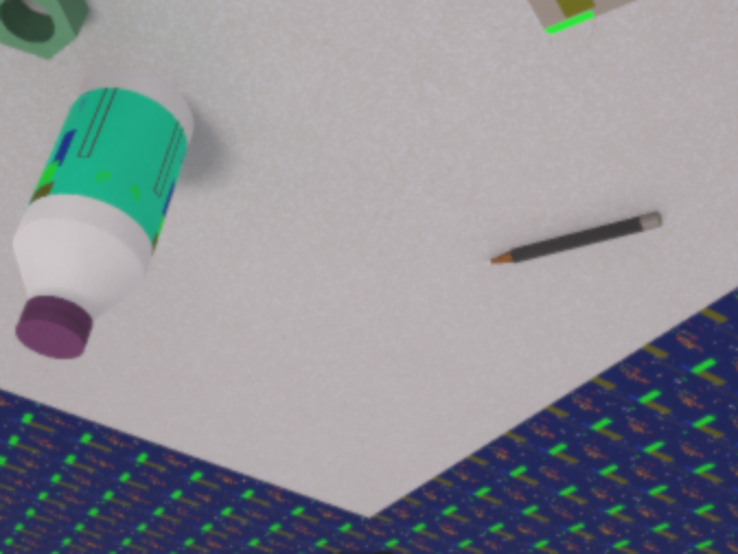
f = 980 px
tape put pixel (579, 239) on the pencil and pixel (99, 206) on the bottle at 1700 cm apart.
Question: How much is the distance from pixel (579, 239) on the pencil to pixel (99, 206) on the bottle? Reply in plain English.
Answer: 1700 cm can't be right. It looks like about 25.4 cm.

